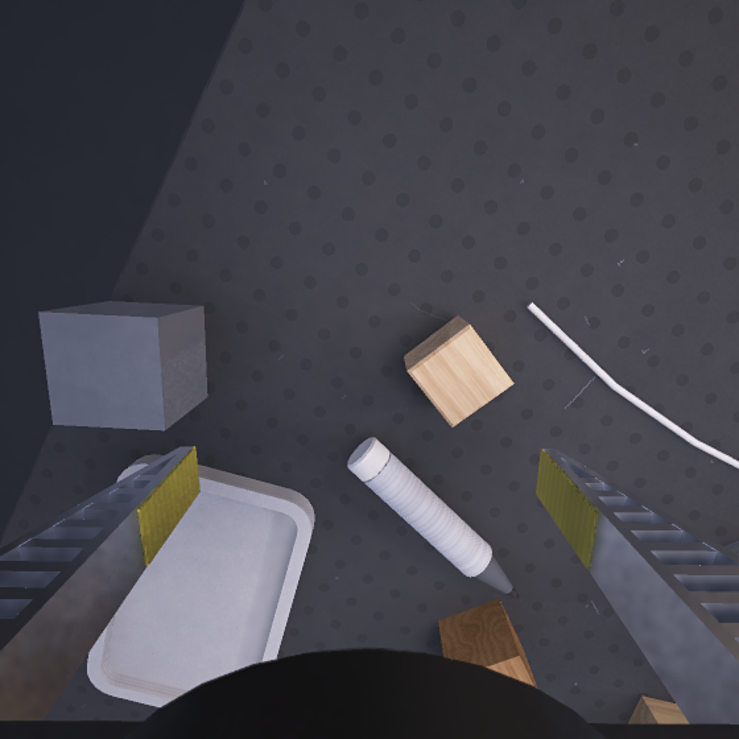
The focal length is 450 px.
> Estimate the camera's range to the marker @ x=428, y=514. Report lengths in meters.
roughly 0.192 metres
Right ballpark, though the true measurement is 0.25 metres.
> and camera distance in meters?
0.25 metres
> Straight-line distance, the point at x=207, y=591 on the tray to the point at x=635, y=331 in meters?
roughly 0.301 metres
